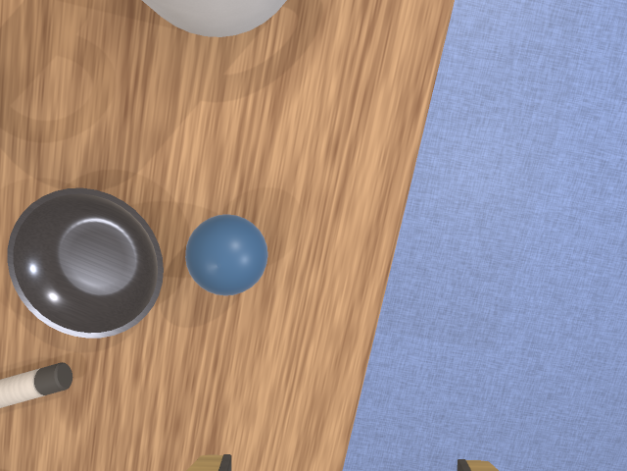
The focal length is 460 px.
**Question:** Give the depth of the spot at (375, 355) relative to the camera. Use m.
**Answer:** 1.098

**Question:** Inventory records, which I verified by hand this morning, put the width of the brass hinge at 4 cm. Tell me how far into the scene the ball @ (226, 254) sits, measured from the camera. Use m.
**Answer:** 0.214

